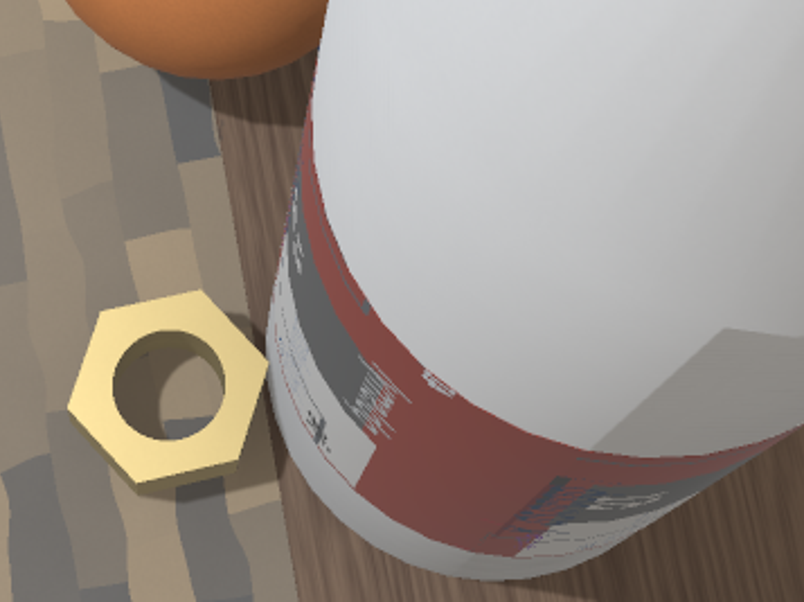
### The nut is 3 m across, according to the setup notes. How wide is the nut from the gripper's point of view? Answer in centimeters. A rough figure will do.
That 3 m doesn't fit this picture. I'd estimate 3 centimetres.

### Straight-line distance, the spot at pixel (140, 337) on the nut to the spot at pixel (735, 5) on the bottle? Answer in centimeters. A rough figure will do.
25 centimetres or so.

